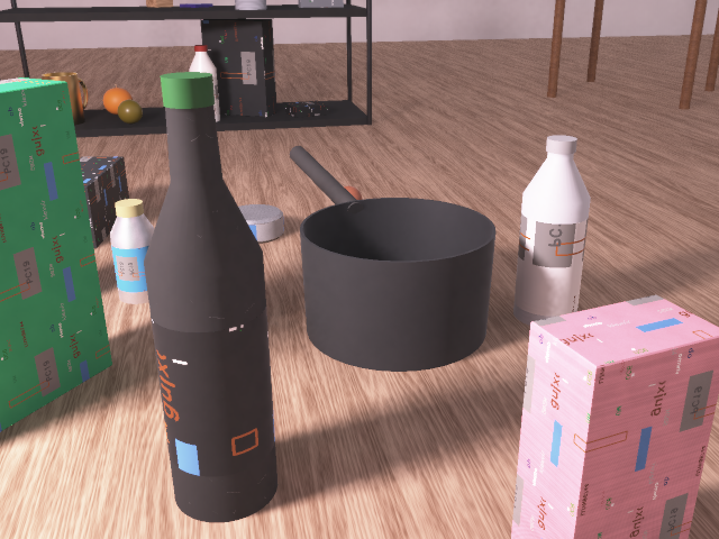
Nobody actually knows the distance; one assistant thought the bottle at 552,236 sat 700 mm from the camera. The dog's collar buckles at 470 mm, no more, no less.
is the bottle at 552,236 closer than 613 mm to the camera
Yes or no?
No

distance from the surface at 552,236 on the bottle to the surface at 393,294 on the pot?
roughly 190 mm

